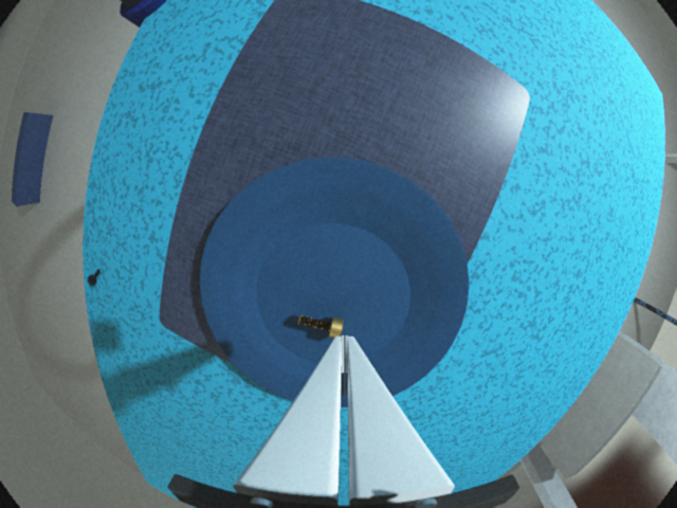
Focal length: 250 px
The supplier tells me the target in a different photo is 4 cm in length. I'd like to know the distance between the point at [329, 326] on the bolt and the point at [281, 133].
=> around 17 cm
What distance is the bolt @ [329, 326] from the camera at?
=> around 21 cm
